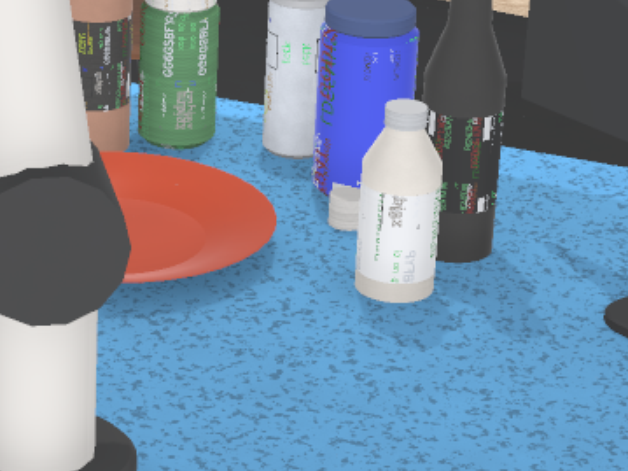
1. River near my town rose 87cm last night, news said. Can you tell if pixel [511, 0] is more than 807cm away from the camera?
no
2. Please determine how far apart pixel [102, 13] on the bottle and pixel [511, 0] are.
roughly 308cm
